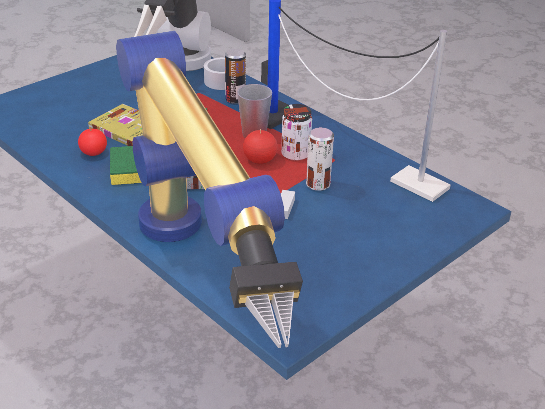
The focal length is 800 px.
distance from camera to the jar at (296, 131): 1.79 meters
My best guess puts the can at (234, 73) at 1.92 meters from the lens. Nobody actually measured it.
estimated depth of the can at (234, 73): 2 meters
